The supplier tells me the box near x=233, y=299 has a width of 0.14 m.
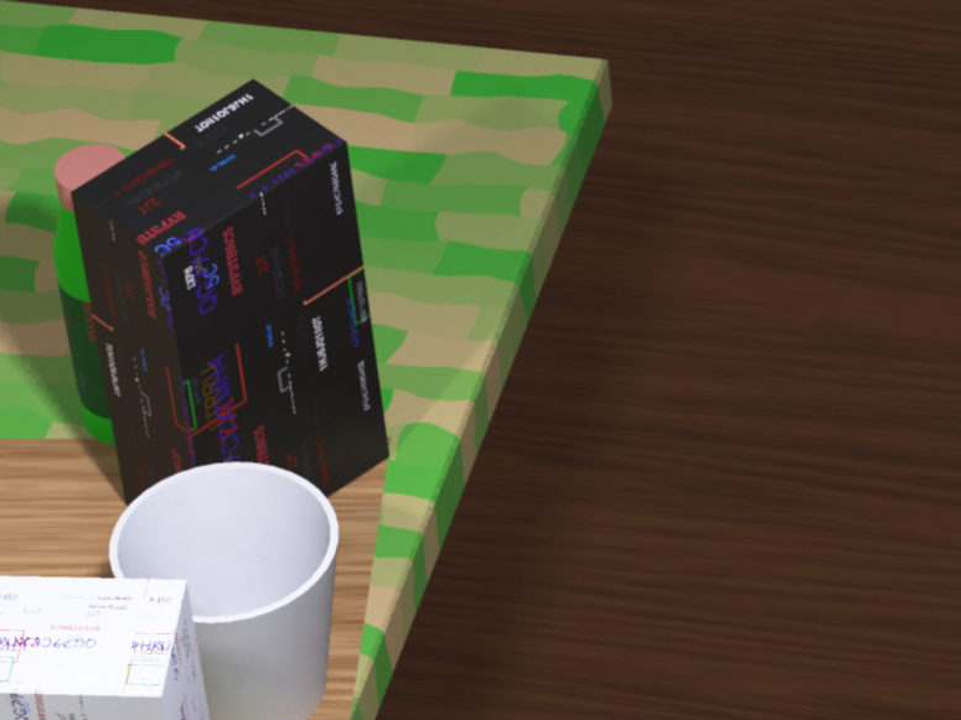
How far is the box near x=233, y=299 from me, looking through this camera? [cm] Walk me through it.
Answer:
Actual span ~ 14.0 cm (as stated)
Edges: (92, 315), (365, 277)
Apparent span = sqrt((365 - 92)**2 + (315 - 277)**2) = 276 px
Focal length ~ 6180 px
Distance = focal length * actual span / apparent span = 6180 * 14.0 / 276 = 313.5 cm
